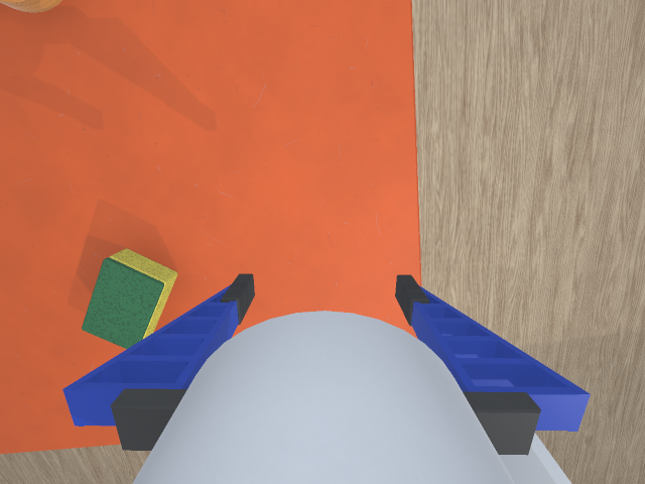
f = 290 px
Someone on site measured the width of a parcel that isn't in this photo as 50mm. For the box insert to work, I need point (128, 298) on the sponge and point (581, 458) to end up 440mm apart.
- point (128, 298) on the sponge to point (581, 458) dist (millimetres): 2211
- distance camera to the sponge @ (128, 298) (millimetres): 279
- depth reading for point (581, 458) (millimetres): 1481
